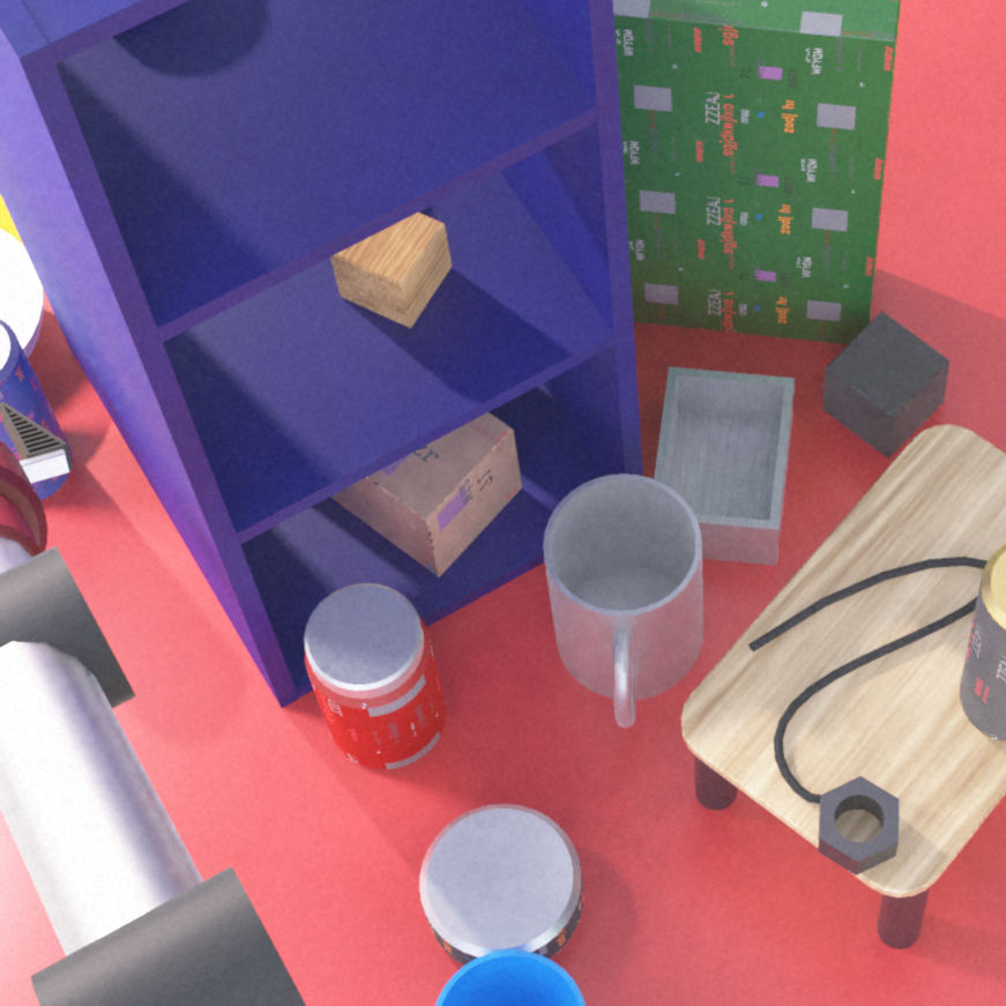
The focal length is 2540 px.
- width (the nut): 0.04 m
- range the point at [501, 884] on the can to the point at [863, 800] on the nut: 0.21 m
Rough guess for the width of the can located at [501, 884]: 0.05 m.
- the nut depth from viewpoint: 1.25 m
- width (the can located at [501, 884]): 0.08 m
